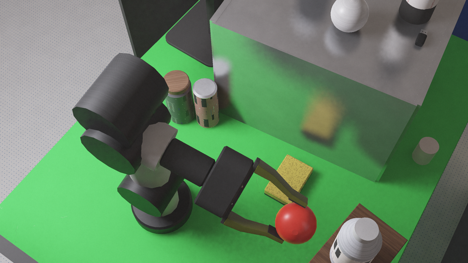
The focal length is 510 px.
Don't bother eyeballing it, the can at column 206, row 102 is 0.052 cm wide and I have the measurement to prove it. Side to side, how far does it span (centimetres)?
That 0.052 cm doesn't fit this picture. I'd estimate 5.1 cm.
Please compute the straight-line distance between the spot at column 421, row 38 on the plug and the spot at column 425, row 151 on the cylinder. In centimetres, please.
29.1 cm
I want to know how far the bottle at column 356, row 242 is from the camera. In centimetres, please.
64.8 cm
